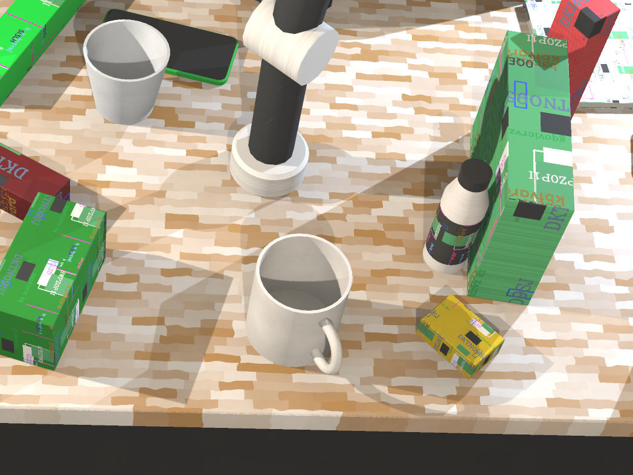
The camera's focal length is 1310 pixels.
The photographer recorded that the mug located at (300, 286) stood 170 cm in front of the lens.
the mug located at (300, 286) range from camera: 170 cm
